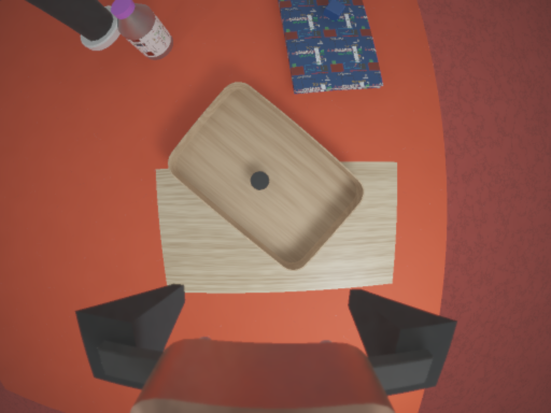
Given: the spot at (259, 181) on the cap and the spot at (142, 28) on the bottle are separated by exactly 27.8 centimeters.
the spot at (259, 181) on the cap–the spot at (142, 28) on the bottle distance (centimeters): 27.8
